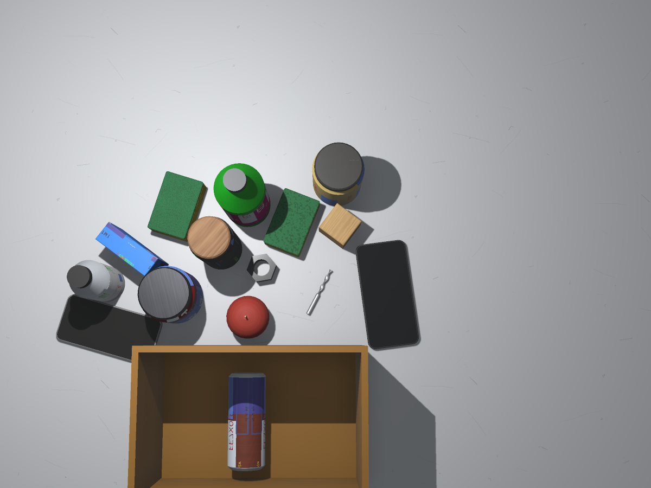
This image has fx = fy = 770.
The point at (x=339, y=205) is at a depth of 113 cm.
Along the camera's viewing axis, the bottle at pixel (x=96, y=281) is 104 cm out.
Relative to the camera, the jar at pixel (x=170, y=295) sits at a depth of 106 cm.
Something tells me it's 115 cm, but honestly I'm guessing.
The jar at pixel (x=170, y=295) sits 106 cm from the camera.
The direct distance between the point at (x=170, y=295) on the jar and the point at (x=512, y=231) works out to 52 cm.
